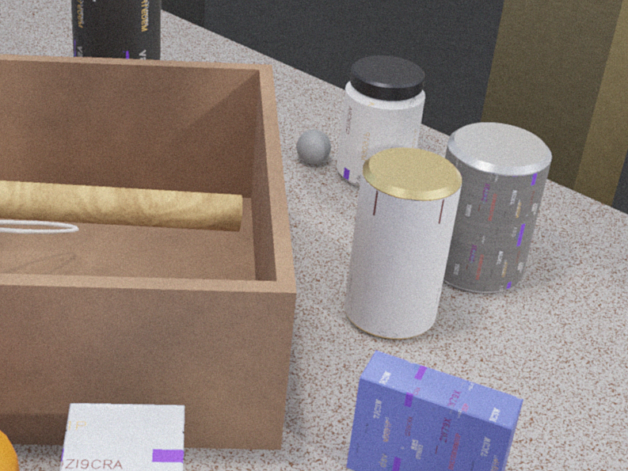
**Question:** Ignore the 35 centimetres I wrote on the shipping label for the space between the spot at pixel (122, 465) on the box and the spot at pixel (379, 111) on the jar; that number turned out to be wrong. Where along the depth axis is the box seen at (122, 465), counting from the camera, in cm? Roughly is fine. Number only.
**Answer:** 53

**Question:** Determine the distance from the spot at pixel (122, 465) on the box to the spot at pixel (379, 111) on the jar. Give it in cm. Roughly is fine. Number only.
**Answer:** 43

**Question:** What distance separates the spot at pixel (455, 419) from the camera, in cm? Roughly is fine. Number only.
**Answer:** 59

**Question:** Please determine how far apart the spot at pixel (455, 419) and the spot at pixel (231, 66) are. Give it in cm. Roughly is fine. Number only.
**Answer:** 36

